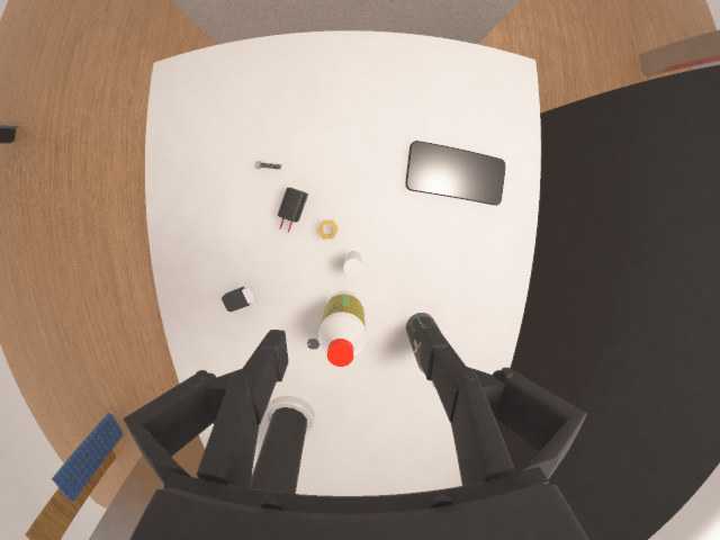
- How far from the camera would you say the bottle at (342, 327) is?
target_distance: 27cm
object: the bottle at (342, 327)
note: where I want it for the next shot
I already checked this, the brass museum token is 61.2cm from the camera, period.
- 33.6cm
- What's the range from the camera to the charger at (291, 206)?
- 37.6cm
